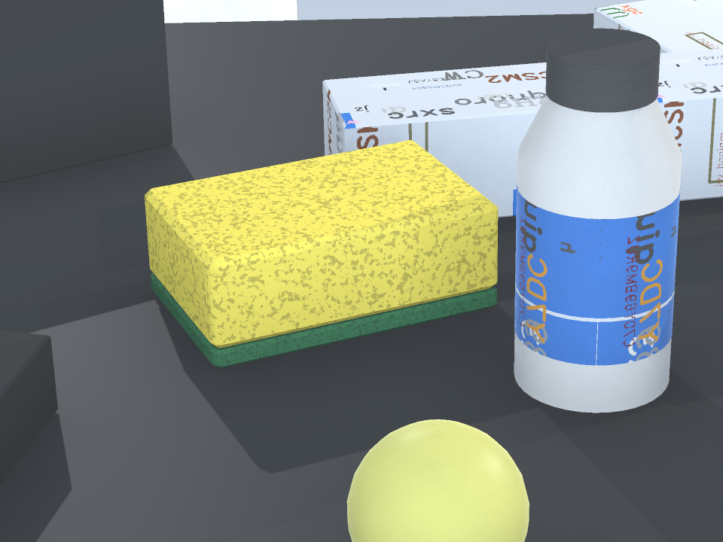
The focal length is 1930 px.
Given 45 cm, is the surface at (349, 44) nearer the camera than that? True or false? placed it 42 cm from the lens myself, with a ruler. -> true
